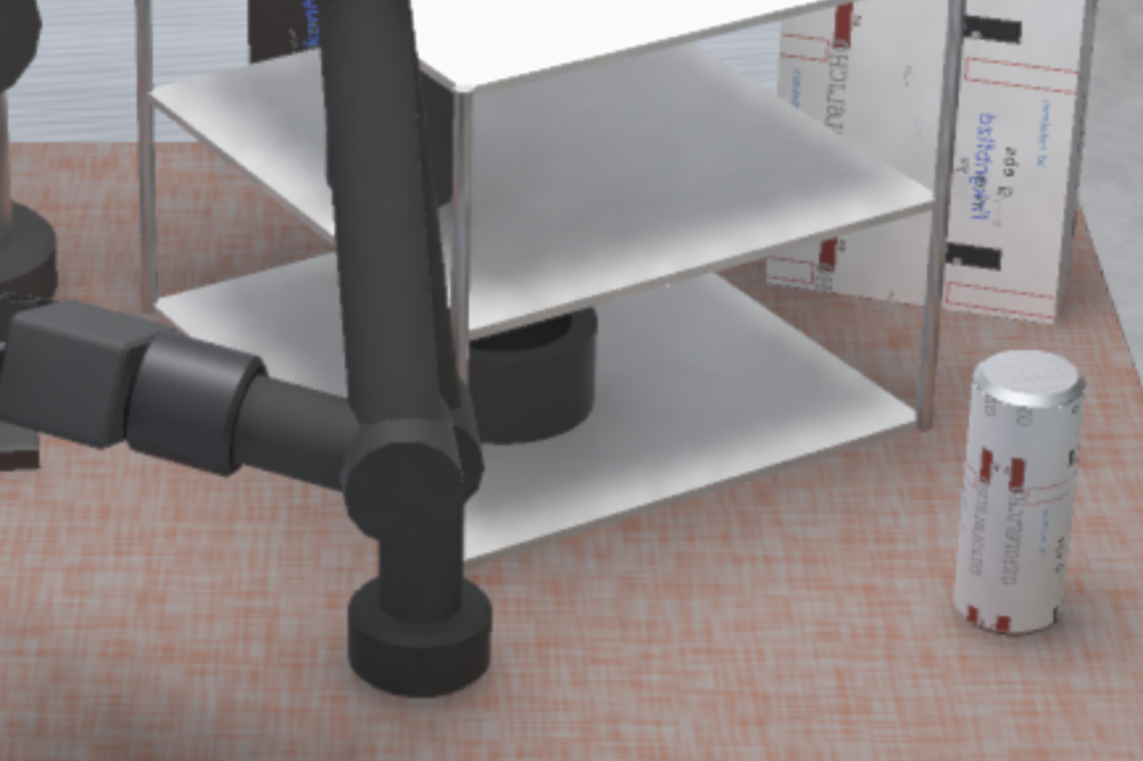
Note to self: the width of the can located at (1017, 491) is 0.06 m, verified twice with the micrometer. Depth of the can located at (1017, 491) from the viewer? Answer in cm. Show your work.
True size = 6.0 cm (as stated)
Edges: (966, 487), (1073, 497)
Size in the image = sqrt((1073 - 966)^2 + (497 - 487)^2) = 107 px
Focal length: about 4040 px
Distance = focal length * true size / size in the image = 4040 * 6.0 / 107 = 226.5 cm
